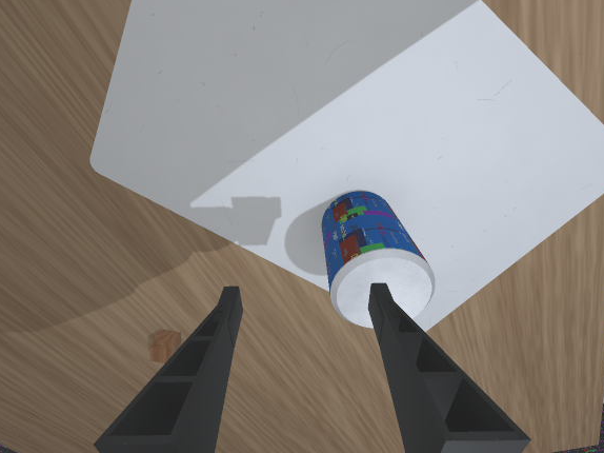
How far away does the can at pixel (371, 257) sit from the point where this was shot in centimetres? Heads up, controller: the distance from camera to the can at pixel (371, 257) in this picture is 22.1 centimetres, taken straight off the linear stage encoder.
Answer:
22.1 cm.
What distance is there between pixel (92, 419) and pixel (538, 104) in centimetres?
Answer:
97 cm.
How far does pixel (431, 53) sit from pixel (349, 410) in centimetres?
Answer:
64.2 cm.
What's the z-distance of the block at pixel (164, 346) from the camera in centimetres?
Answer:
43.6 cm.
